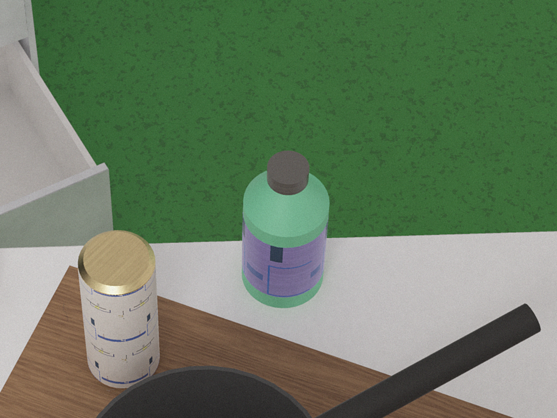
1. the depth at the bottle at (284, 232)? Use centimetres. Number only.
135
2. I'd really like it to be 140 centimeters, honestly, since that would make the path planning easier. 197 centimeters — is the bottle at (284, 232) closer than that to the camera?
Yes
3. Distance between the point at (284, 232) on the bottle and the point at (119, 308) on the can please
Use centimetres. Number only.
14
